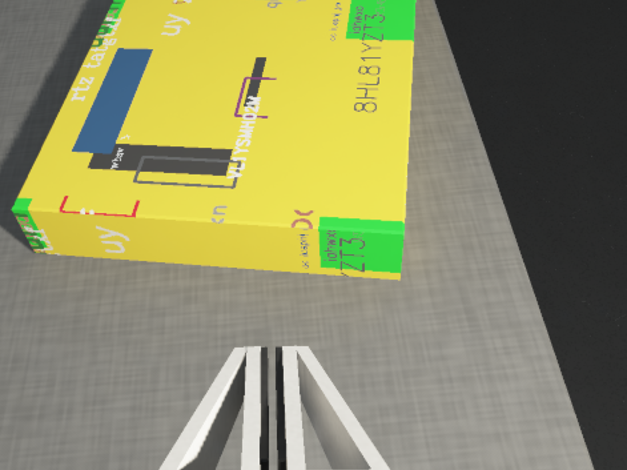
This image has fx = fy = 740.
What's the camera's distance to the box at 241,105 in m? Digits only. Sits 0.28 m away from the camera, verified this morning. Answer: 0.28
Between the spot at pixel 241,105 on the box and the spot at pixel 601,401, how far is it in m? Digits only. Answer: 0.75
